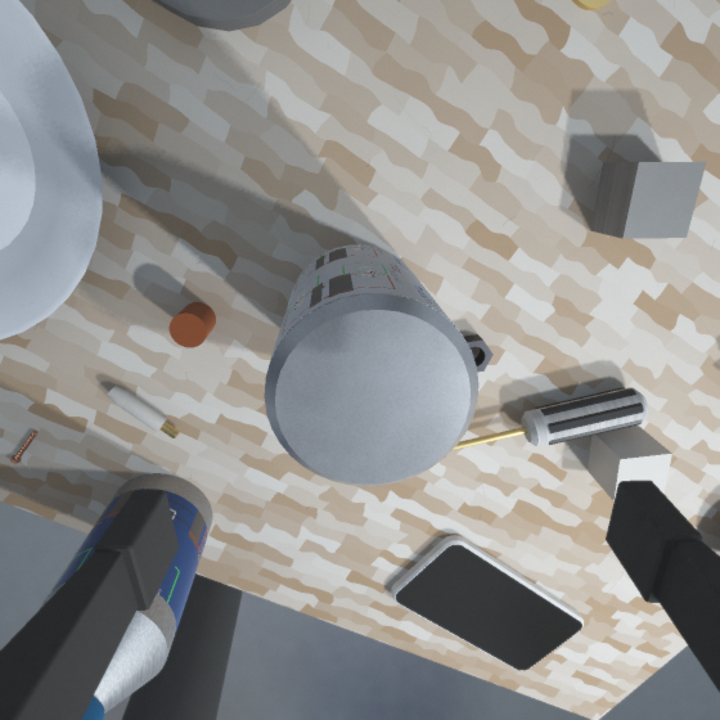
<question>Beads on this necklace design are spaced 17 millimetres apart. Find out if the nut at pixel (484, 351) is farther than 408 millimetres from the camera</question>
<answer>no</answer>
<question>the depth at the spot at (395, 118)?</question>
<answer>221 millimetres</answer>
